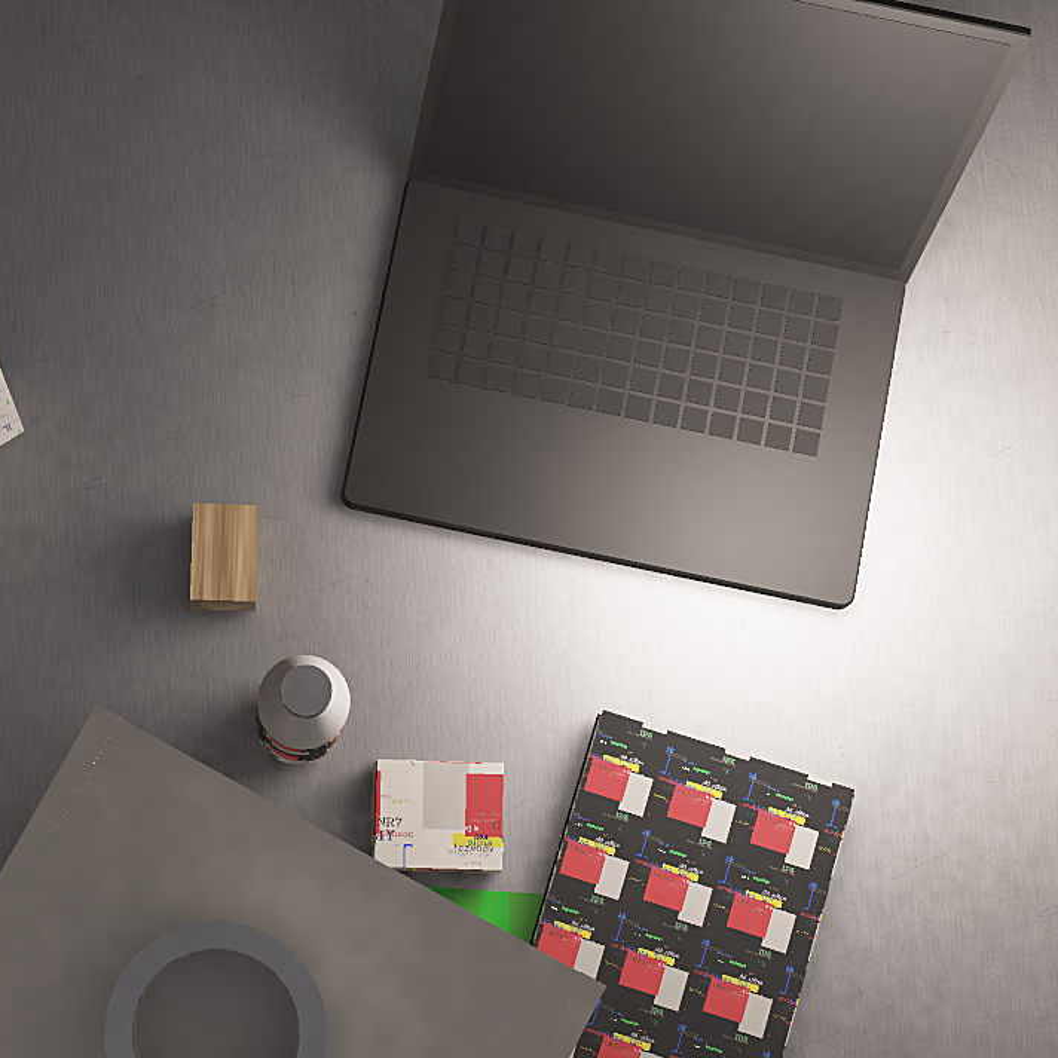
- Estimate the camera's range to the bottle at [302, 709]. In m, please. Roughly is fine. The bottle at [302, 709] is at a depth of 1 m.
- From what you told me, 1 m.
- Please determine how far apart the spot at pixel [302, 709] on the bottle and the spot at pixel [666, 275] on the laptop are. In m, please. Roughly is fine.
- 0.3 m
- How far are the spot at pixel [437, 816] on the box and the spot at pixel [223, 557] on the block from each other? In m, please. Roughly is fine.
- I get 0.2 m.
